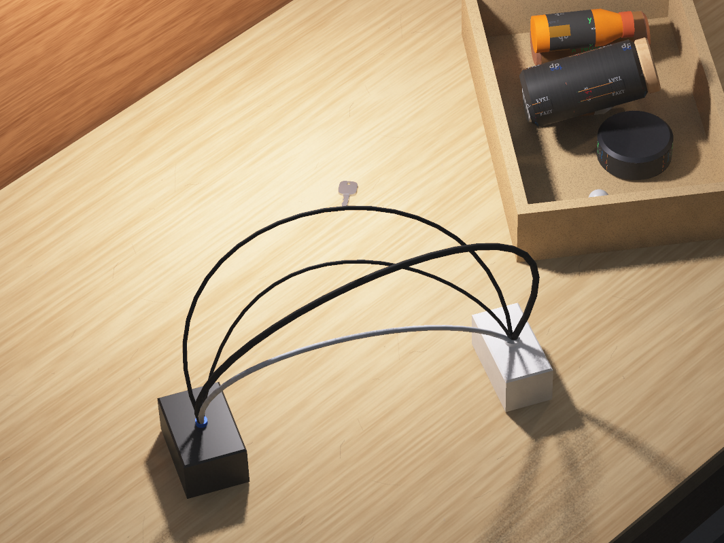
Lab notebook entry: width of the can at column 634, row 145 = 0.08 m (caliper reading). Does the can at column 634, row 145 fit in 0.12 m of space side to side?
Yes.
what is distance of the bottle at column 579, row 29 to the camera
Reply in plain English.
2.99 m from the camera.
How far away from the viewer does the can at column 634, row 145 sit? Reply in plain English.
The camera is 2.92 m from the can at column 634, row 145.
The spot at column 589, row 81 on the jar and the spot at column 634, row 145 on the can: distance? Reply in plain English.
It comes to 0.09 m.
